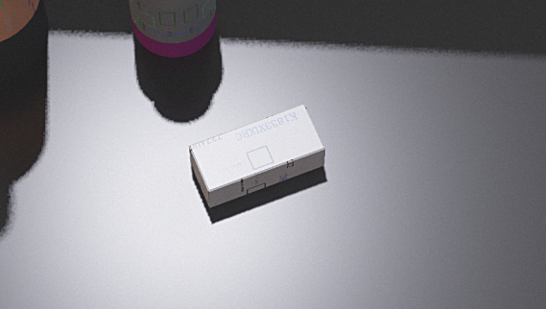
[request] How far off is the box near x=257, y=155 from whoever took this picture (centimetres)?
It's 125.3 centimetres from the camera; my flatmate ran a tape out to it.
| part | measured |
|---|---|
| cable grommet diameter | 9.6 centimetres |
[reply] 125.3 centimetres
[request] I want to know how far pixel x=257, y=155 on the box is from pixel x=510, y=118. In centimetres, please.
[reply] 17.3 centimetres
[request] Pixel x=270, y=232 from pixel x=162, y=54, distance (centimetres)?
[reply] 14.7 centimetres
